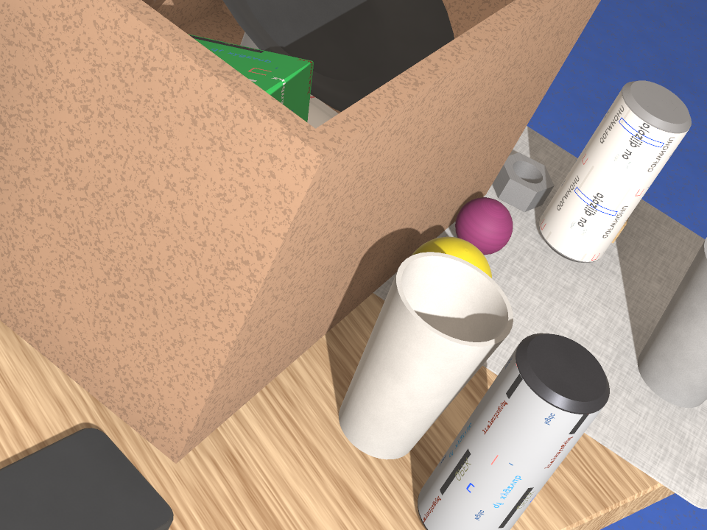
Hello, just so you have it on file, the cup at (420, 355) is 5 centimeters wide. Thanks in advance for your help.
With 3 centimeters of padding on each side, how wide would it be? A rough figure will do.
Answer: 11 centimeters
